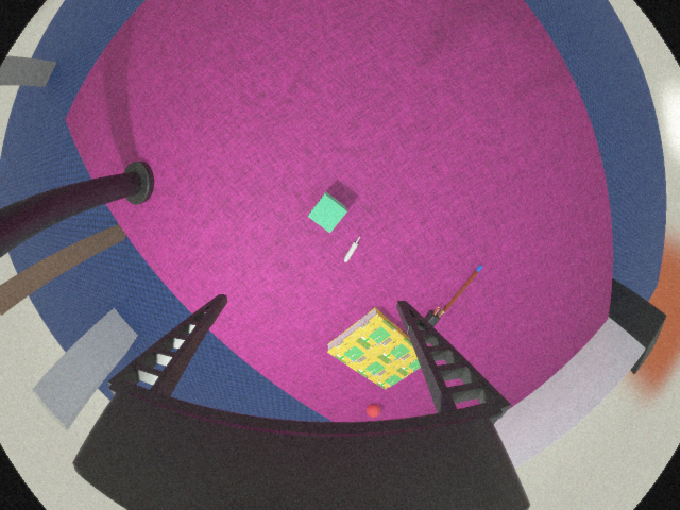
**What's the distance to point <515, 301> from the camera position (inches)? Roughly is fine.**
19

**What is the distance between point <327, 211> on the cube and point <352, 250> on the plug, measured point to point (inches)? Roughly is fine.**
4

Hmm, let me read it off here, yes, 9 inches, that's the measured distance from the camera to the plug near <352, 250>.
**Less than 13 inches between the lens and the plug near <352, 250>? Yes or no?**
Yes

